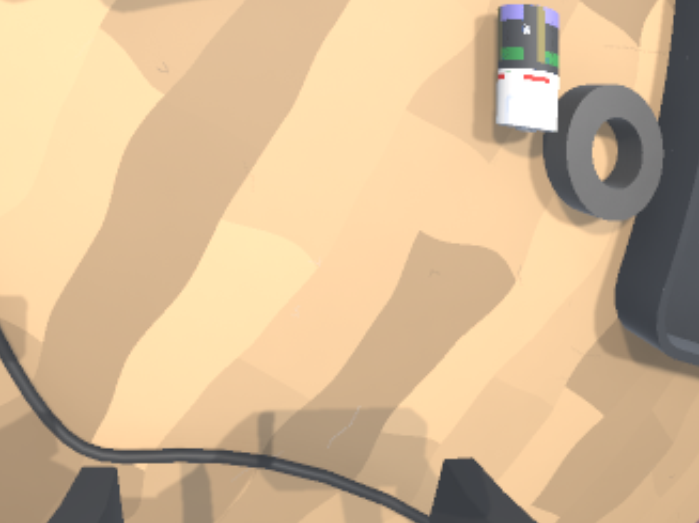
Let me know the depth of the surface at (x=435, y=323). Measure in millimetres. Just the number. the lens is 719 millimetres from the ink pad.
245
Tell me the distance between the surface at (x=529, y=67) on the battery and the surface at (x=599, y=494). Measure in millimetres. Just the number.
261
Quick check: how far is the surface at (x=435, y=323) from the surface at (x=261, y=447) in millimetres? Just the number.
99
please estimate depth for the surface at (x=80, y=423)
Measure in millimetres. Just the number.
218
